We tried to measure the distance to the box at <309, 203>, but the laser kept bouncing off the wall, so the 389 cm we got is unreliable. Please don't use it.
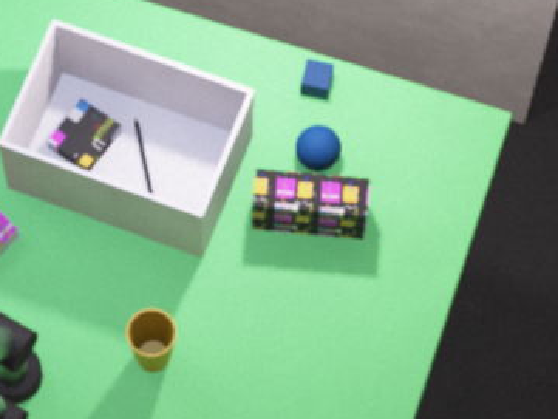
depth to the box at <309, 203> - 359 cm
